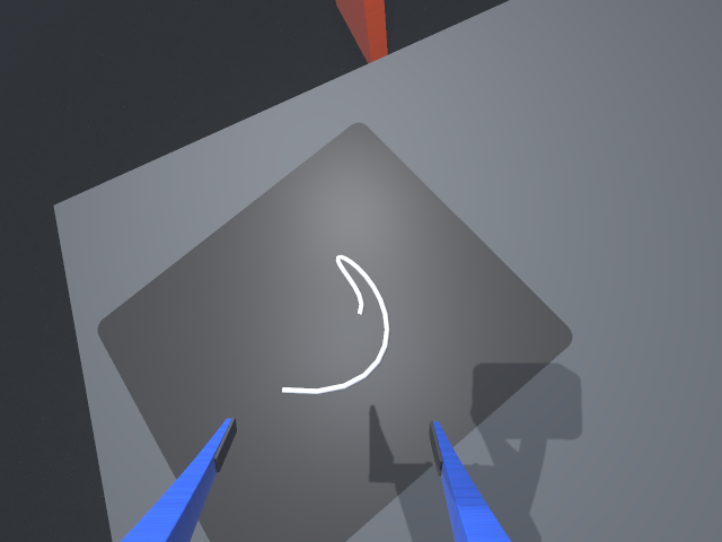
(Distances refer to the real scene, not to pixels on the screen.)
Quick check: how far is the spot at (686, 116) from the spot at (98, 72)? 2.365 metres.
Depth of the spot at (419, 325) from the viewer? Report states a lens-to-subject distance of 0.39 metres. 0.39 metres.
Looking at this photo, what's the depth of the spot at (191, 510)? 0.111 metres.
